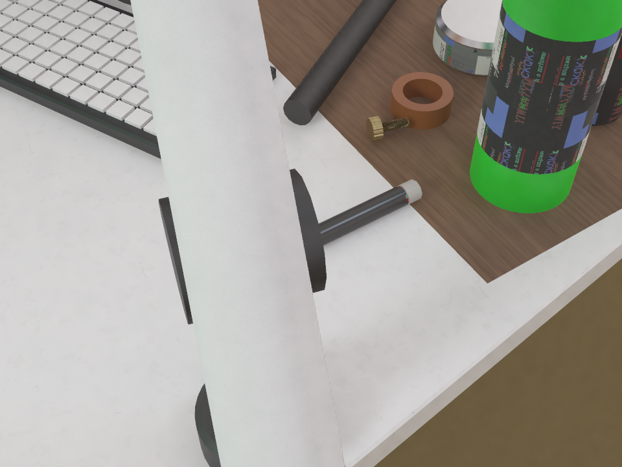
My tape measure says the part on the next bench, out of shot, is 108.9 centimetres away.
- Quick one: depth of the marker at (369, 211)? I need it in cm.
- 58.4 centimetres.
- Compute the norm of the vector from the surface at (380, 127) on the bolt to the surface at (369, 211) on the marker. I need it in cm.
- 8.7 centimetres.
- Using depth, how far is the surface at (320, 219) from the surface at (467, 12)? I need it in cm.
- 24.5 centimetres.
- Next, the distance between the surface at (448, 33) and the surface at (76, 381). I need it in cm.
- 41 centimetres.
